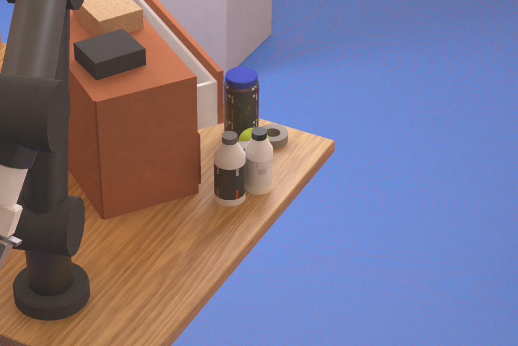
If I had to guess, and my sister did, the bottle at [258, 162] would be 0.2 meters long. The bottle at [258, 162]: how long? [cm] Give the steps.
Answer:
Distance from the camera ≈ 267.6 cm
Edge pixels: (259, 126), (259, 194)
Size in the image = 194 - 126 = 68 px
Focal length ≈ 1370 px
Physical size = distance from the camera * size in the image / focal length = 267.6 * 68 / 1370 = 13.3 cm
